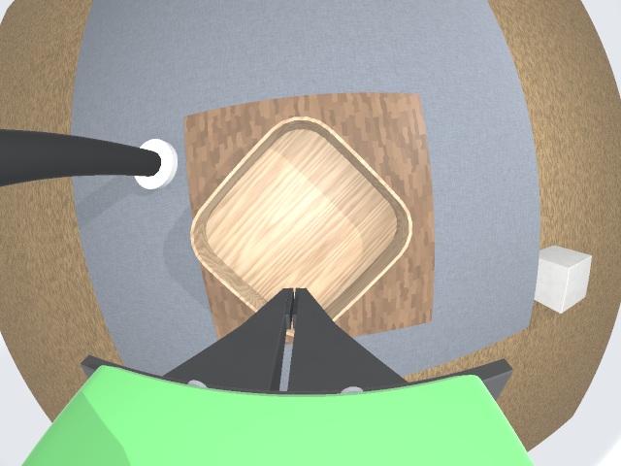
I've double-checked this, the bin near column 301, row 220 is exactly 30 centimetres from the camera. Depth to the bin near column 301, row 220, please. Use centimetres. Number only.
30
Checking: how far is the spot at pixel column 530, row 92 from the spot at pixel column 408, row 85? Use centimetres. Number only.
131.4
